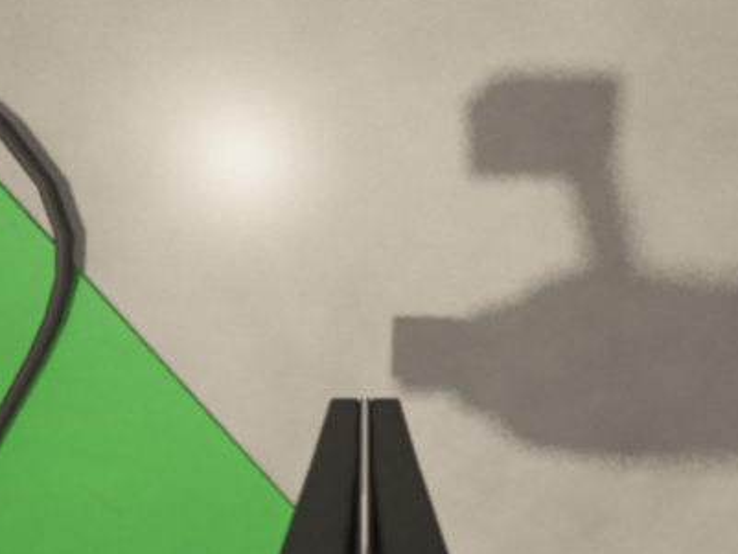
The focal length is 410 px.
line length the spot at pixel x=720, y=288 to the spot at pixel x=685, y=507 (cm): 8.9
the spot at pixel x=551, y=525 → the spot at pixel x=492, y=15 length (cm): 17.9
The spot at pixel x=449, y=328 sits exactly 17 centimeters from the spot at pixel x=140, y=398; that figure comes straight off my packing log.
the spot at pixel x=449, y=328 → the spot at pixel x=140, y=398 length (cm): 17
